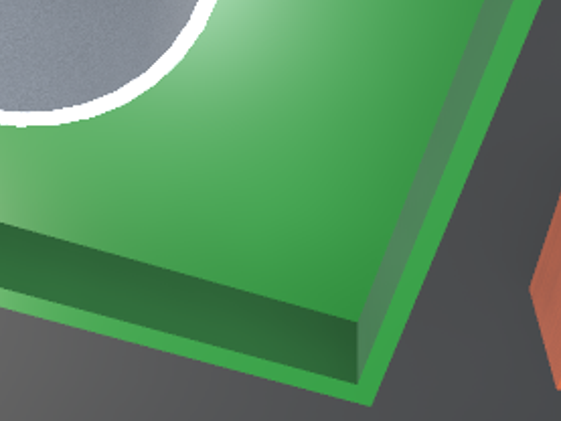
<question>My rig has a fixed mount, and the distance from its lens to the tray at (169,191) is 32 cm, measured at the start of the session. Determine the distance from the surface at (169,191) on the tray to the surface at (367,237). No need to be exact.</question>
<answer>about 6 cm</answer>
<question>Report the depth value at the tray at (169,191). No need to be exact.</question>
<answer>32 cm</answer>
